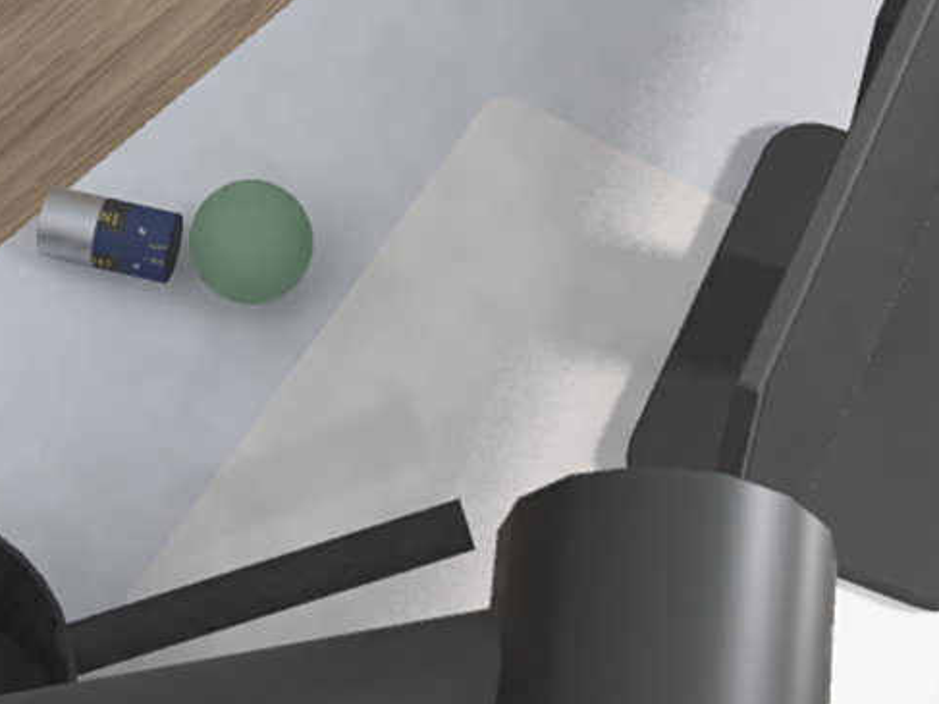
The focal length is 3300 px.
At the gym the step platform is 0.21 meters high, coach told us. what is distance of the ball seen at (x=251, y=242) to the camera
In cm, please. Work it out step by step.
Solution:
True size ≈ 5.5 cm
Endpoints: (189, 242), (311, 242)
Size in pixels = 311 - 189 = 122 px
Distance from the camera = focal length * true size / size in pixels = 3300 * 5.5 / 122 = 148.8 cm
